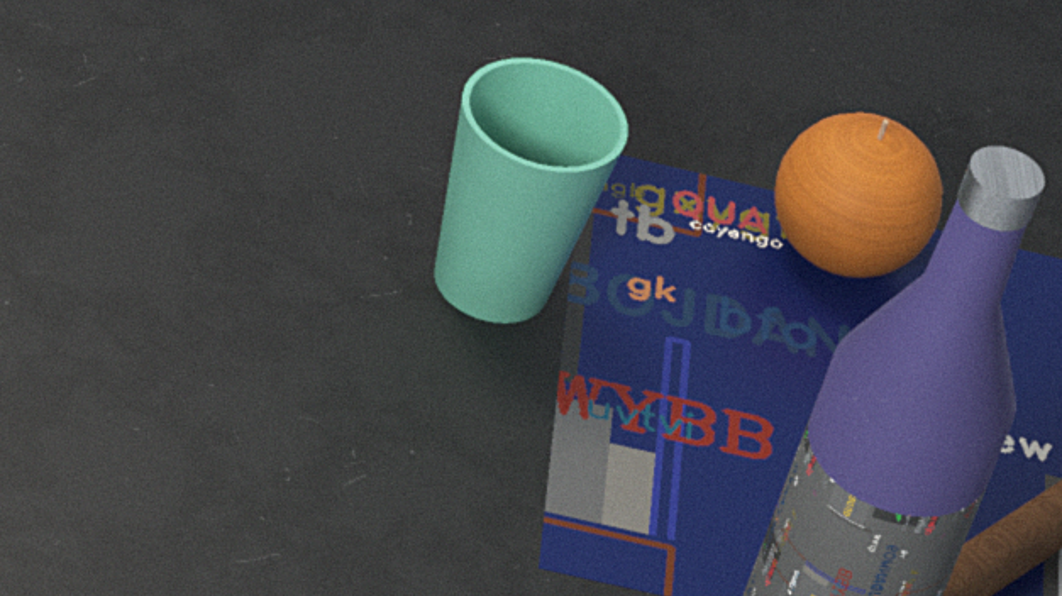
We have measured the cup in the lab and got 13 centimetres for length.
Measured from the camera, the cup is 292 centimetres away.
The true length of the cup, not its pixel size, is 13 centimetres.
